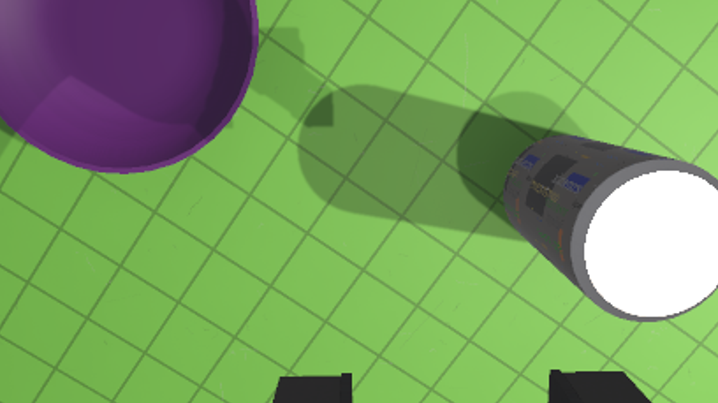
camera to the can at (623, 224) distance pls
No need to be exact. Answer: Approx. 23cm.
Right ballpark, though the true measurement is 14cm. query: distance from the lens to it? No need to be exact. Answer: 14cm.
